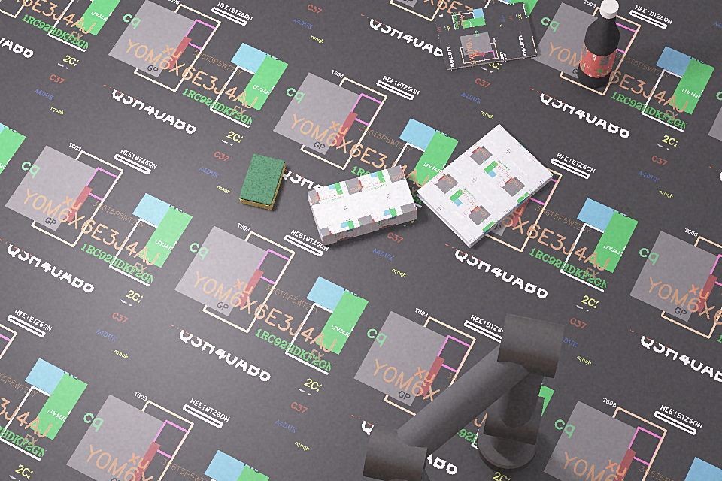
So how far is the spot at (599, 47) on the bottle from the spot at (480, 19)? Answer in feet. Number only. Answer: 0.9
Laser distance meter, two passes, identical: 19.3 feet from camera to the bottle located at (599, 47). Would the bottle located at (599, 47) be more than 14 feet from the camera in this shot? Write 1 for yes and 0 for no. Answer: 1
